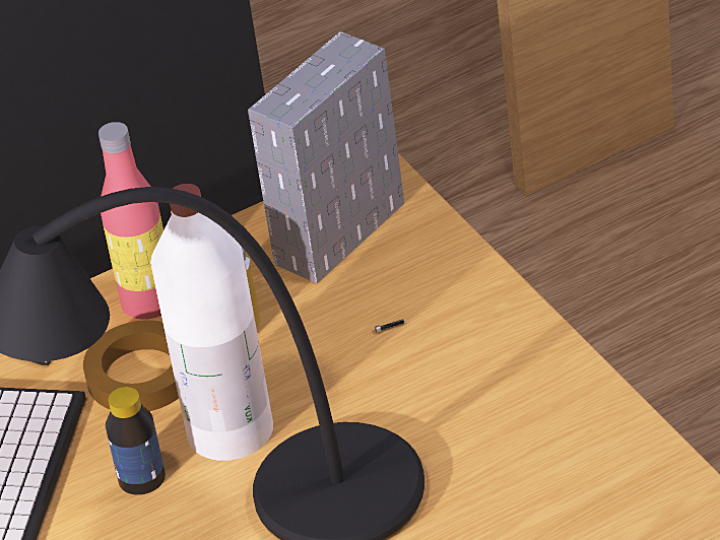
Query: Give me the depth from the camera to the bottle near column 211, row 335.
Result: 2.73 metres
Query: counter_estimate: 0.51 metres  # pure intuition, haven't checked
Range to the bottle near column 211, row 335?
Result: 2.73 metres
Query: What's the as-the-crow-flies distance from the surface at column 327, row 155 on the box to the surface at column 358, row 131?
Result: 0.05 metres
